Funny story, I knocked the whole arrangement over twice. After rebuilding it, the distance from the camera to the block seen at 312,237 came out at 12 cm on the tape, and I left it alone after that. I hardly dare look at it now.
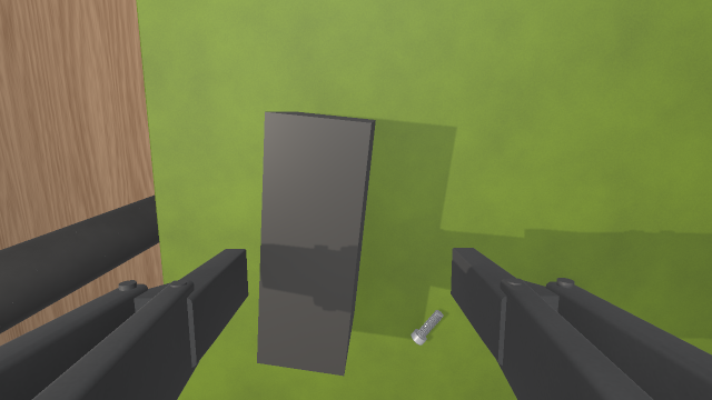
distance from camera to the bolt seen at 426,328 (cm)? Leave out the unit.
16.7
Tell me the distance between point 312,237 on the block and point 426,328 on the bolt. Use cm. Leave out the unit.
8.4
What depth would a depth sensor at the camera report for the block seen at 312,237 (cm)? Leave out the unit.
12
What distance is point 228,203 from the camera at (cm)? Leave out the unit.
16.6
